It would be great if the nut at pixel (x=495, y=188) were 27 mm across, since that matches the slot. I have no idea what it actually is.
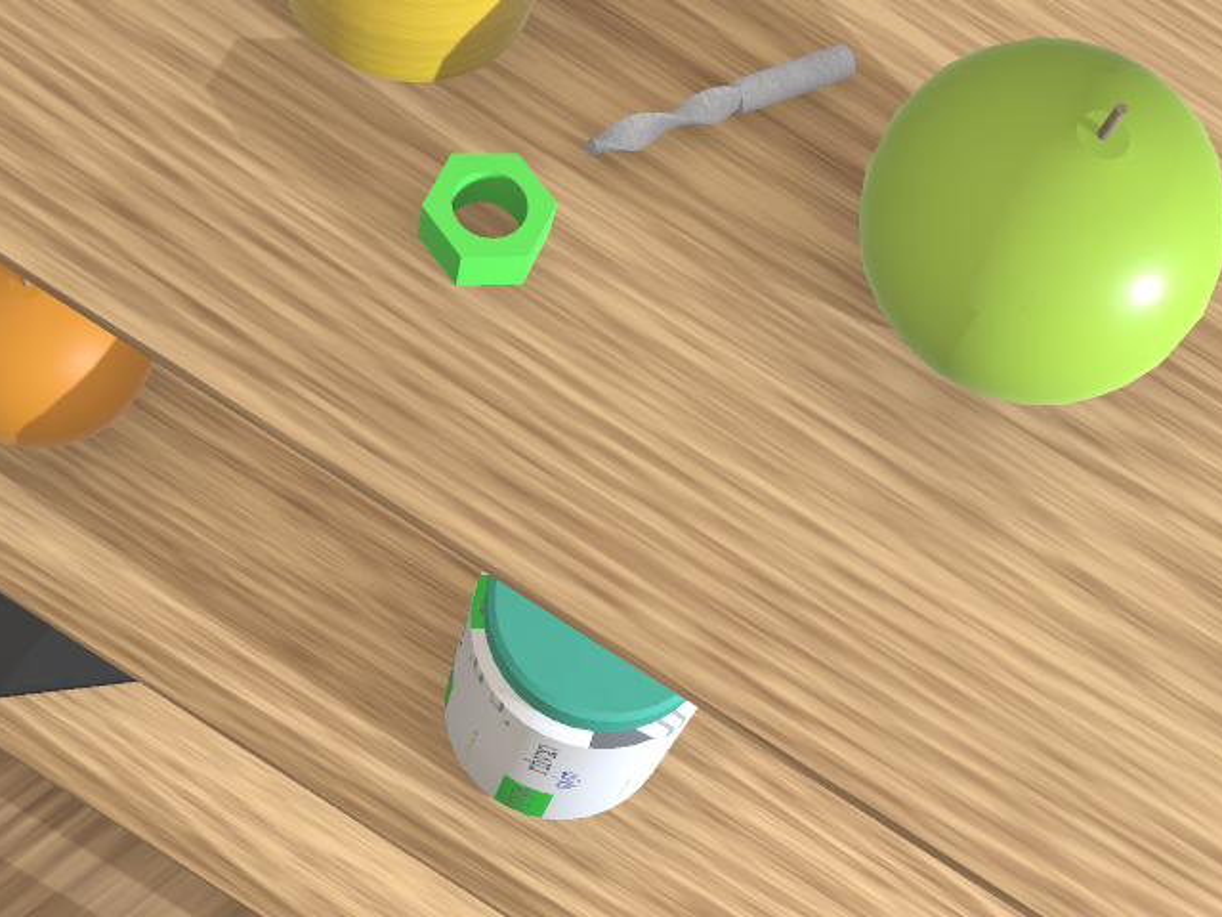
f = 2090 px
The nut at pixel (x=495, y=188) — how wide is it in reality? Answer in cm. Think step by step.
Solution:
Distance ~ 45.6 cm
Opposite edges: (432, 190), (540, 248)
Size in pixels = sqrt((540 - 432)**2 + (248 - 190)**2) = 123 px
Physical size = distance * size in pixels / focal length = 45.6 * 123 / 2090 = 2.7 cm
